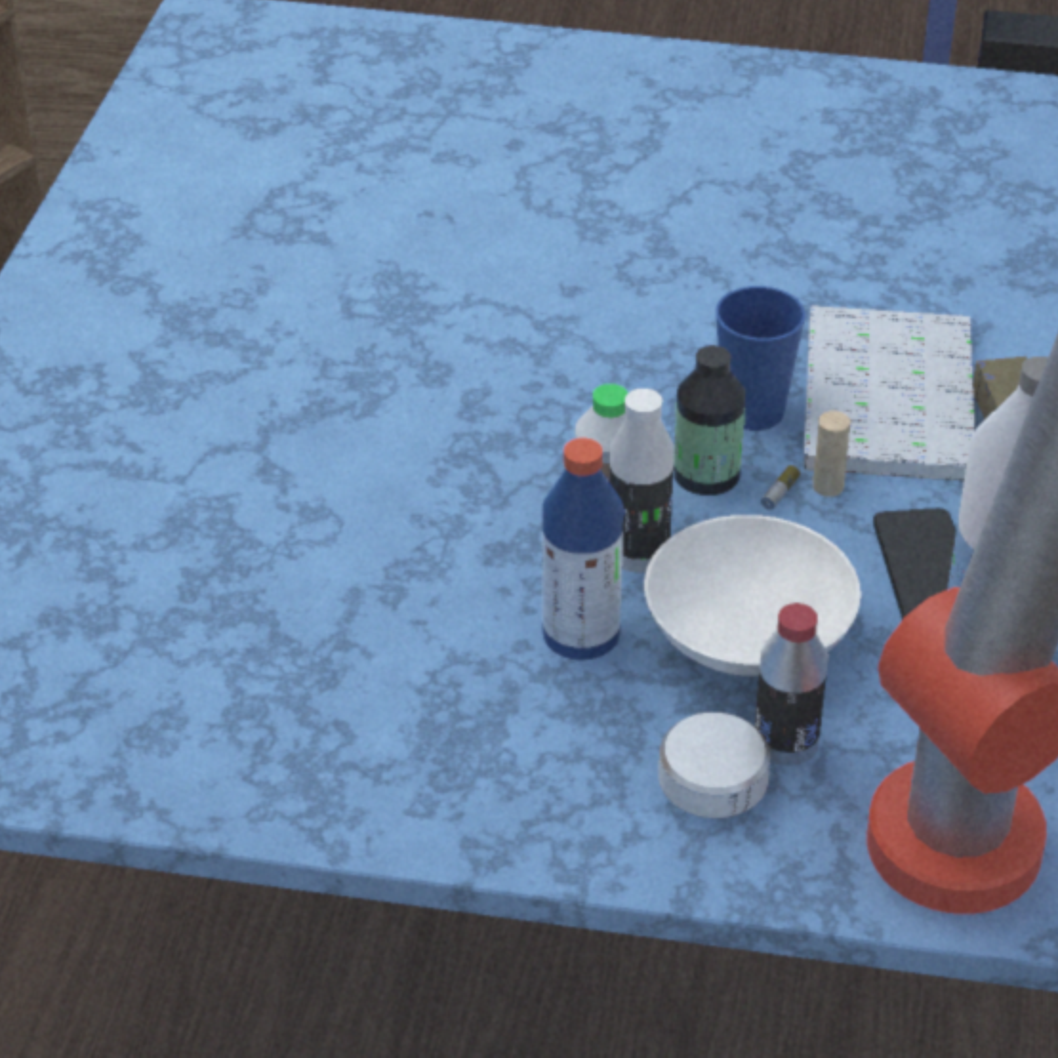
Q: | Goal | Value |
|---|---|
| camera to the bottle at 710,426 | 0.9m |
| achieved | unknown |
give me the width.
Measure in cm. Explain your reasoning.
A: Depth: about 204.3 cm
Edges: (675, 419), (742, 421)
Apparent size = sqrt((742 - 675)^2 + (421 - 419)^2) = 67 px
Focal length: about 2370 px
Actual size = depth * apparent size / focal length = 204.3 * 67 / 2370 = 5.8 cm
